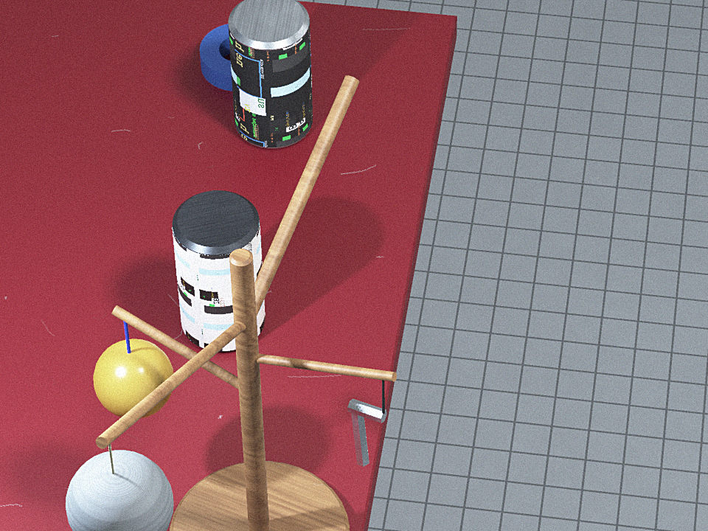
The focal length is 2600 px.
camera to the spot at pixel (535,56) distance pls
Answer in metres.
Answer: 3.18
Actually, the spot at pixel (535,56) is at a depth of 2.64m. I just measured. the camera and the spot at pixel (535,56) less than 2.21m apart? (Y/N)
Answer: N
